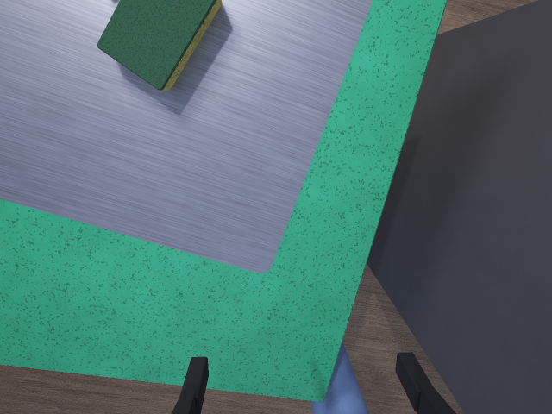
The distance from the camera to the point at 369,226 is 0.418 m.
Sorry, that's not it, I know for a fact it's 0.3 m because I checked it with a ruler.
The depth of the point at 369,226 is 0.3 m.
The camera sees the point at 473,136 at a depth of 0.466 m.
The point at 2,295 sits 0.302 m from the camera.
